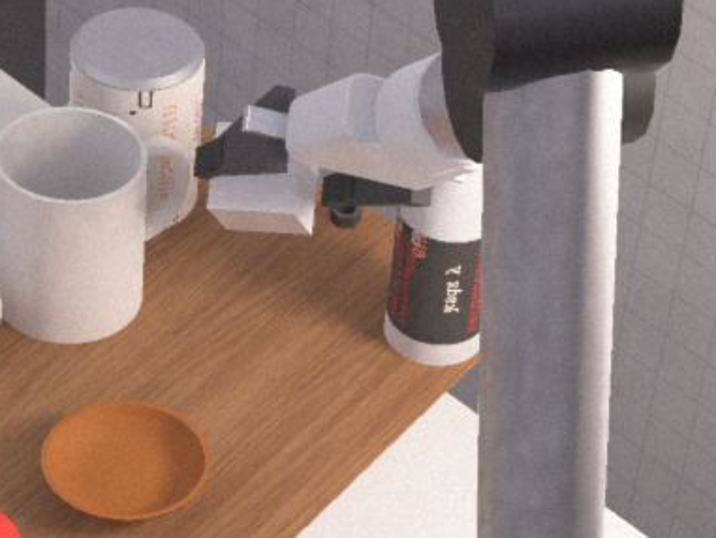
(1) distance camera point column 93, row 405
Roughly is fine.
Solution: roughly 153 cm
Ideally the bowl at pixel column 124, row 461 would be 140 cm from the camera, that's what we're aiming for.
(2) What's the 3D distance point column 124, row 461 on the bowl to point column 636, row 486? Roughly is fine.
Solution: roughly 65 cm
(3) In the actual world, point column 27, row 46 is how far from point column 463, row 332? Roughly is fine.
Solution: roughly 129 cm
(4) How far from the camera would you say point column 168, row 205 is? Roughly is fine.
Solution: roughly 162 cm
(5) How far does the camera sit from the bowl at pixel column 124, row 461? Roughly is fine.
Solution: roughly 152 cm
